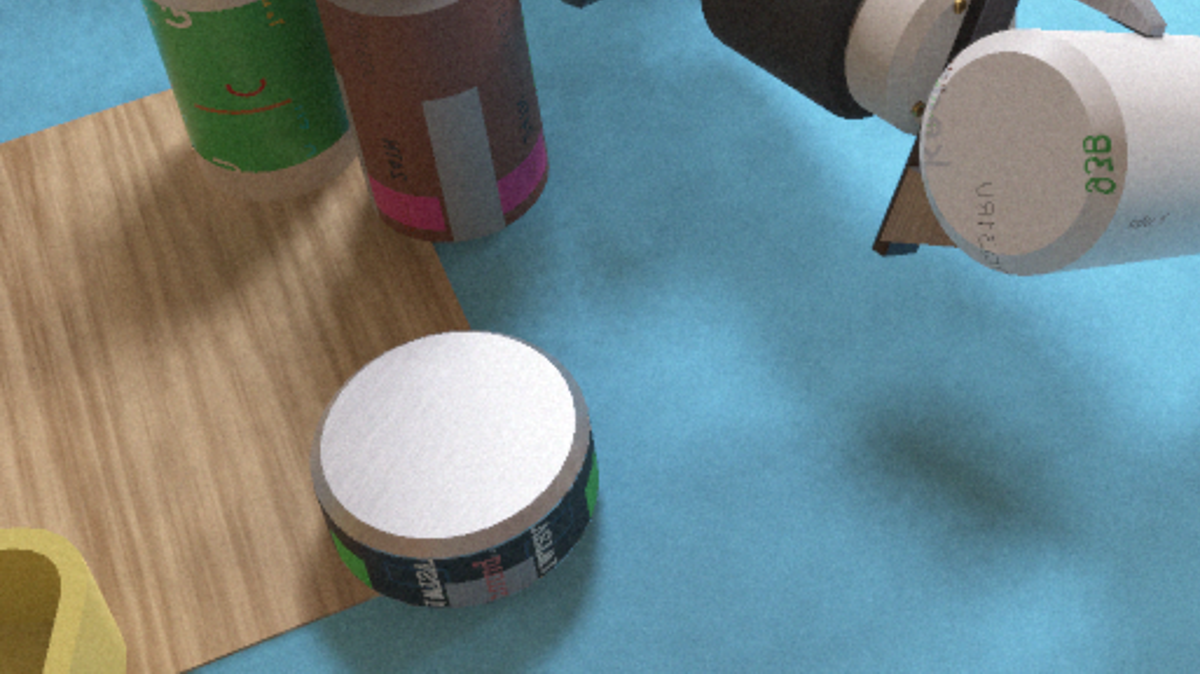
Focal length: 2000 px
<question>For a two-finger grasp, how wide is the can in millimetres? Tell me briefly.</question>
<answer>Around 82 mm across.</answer>
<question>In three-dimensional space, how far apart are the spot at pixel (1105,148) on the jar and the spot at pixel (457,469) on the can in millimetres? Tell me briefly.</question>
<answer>Straight line: 219 mm.</answer>
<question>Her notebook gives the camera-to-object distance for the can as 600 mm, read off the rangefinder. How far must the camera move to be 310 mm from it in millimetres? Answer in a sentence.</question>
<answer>It works out to 290 mm.</answer>
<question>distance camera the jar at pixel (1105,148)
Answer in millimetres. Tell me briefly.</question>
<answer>515 mm.</answer>
